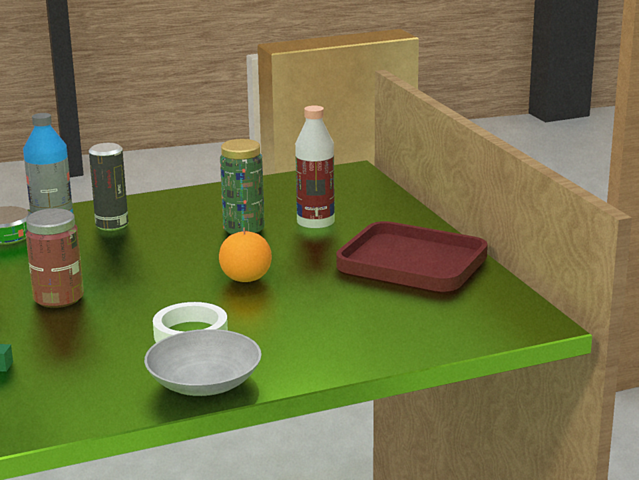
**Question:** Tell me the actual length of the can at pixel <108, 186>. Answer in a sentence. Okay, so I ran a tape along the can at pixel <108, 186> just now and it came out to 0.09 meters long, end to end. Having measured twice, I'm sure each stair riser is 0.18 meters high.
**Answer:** That's given as 0.09 meters.

